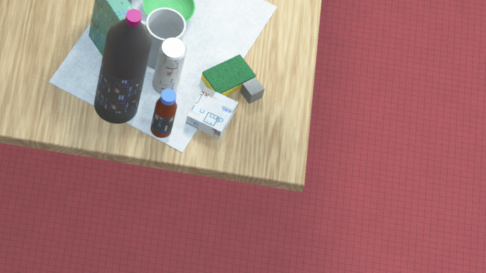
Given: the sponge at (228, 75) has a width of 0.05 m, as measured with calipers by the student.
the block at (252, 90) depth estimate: 3.85 m
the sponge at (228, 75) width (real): 0.05 m
